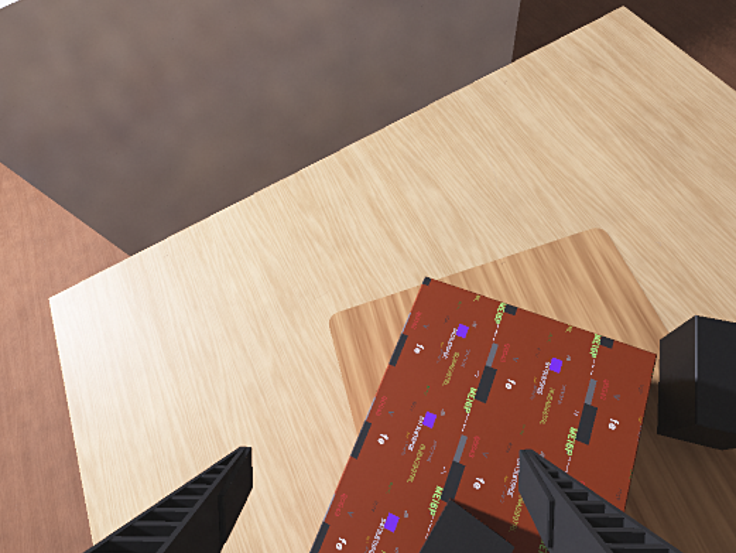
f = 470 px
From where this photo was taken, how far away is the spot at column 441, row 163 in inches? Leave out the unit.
17.9
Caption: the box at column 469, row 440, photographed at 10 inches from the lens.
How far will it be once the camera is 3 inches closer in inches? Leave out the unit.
7
